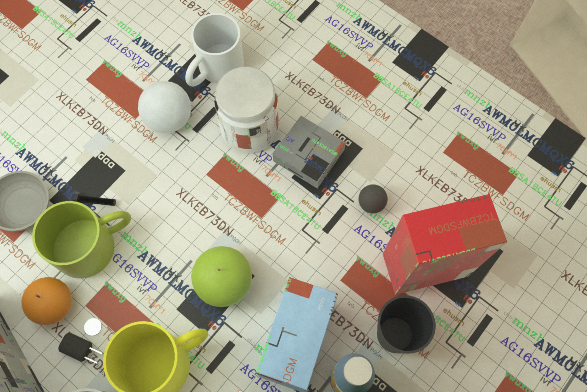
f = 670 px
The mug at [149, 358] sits 33.7 inches from the camera.
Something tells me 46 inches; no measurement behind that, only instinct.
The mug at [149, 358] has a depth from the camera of 33.7 inches.
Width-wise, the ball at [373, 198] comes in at 1.5 inches.
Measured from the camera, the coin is 34.3 inches away.
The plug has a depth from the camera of 33.3 inches.
